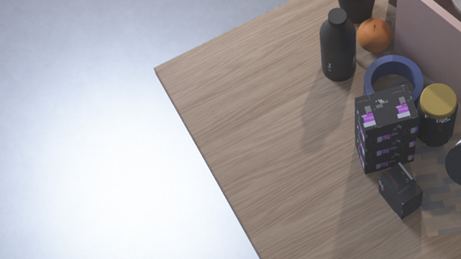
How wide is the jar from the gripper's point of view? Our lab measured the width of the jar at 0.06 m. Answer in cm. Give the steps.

True size ≈ 6.0 cm (from the question)
Answer: 6.0 cm
